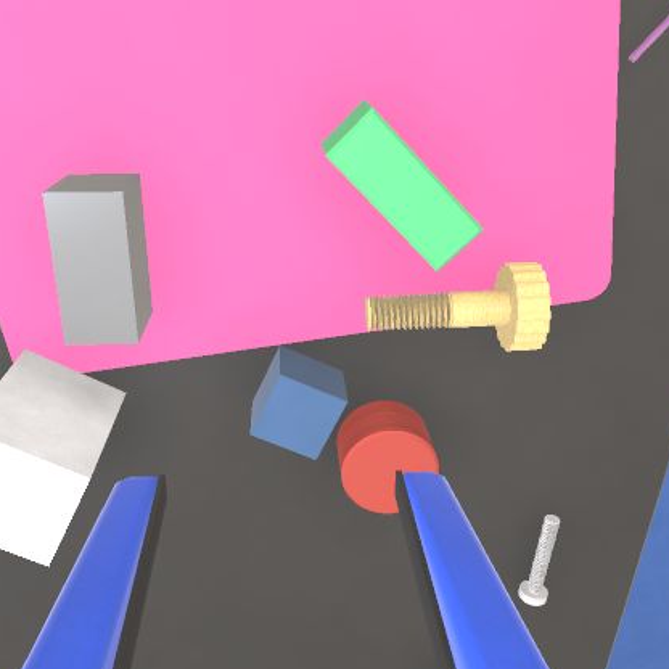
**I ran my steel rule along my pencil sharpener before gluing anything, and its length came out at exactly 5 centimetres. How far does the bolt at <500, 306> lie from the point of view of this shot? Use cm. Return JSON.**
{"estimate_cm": 32.3}

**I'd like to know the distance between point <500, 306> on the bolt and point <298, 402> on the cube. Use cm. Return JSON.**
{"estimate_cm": 9.7}

